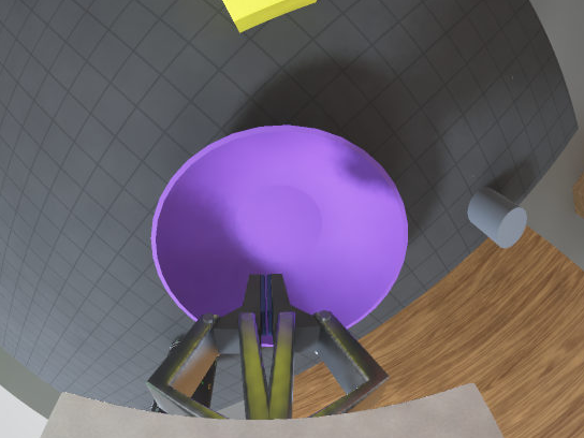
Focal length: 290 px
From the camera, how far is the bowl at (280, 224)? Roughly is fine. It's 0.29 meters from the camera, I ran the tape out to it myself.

0.29 meters

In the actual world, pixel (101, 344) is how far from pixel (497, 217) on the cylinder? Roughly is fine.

0.59 meters

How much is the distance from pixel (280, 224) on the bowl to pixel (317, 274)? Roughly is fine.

0.07 meters

